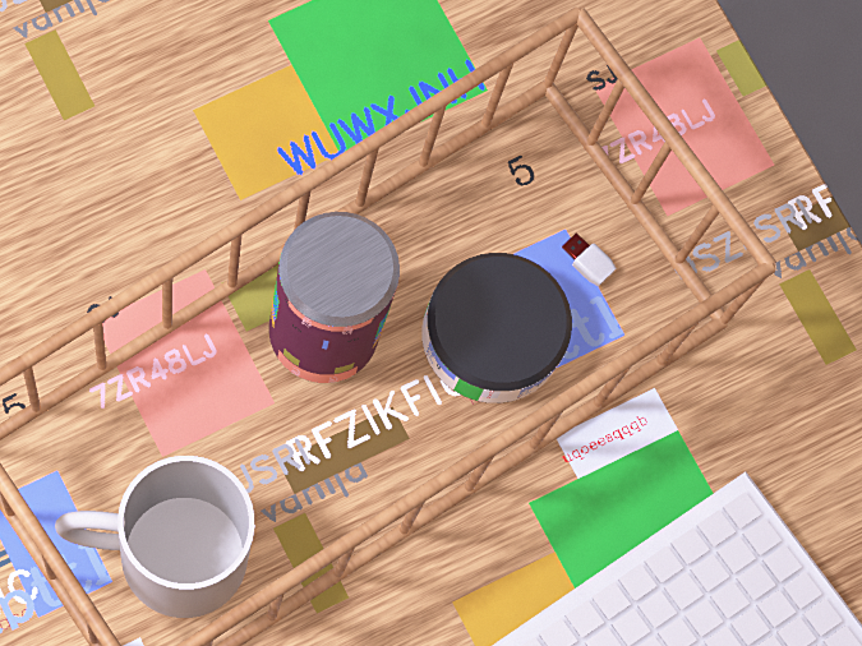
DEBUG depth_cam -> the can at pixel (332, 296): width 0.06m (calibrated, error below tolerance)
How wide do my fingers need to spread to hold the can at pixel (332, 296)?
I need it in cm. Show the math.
Actual span ~ 6.0 cm (given)
No estimate is needed, so the answer is 6.0 cm.
